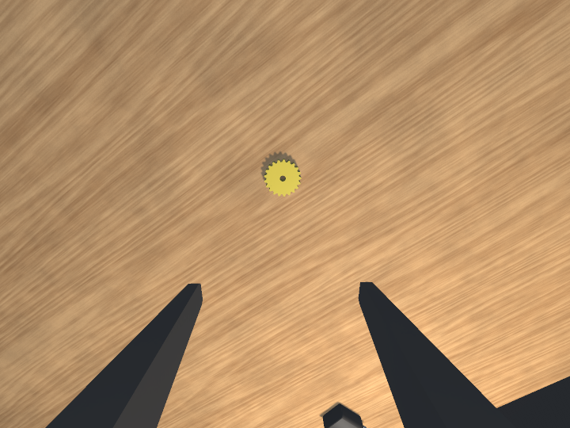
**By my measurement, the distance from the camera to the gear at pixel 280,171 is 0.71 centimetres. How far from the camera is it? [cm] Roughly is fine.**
0.71 centimetres can't be right. It looks like about 27 centimetres.

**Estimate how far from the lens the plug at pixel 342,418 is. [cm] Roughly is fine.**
~39 centimetres.

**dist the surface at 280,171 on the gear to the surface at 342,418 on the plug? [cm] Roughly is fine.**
~38 centimetres.

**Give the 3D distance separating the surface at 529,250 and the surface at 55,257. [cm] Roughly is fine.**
~57 centimetres.

